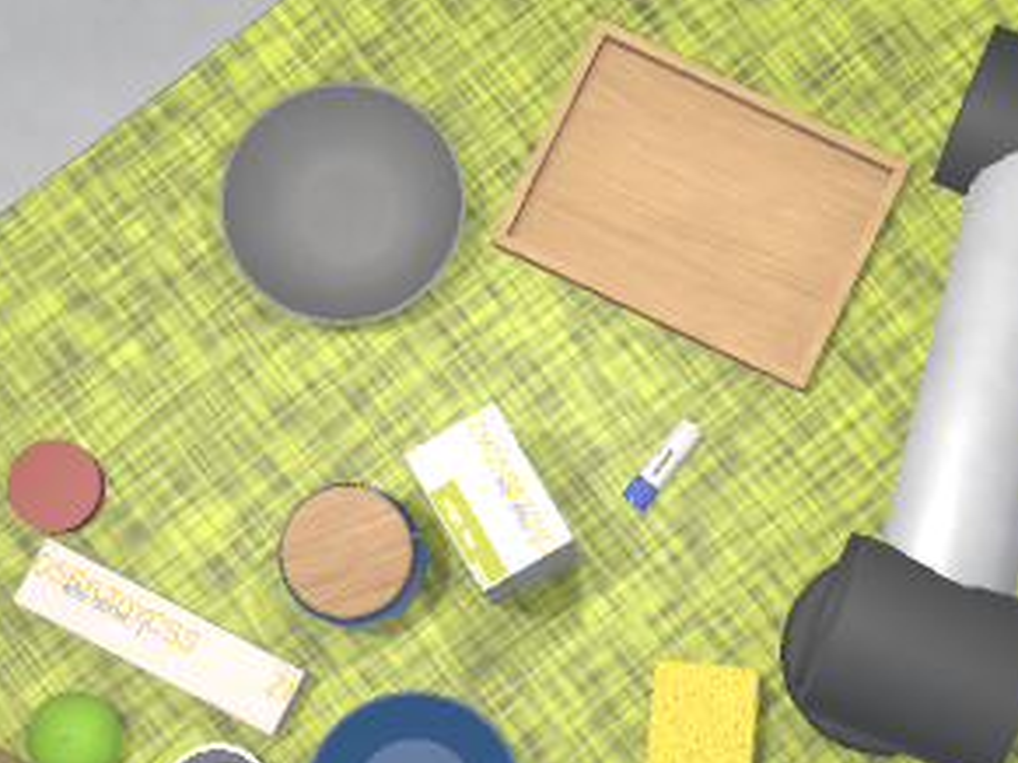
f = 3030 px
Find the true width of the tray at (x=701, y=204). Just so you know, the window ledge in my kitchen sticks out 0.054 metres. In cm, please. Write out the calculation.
Distance ~ 199.5 cm
Opposite edges: (543, 130), (856, 279)
Span in pixels = sqrt((856 - 543)**2 + (279 - 130)**2) = 347 px
Physical span = distance * span in pixels / focal length = 199.5 * 347 / 3030 = 22.8 cm
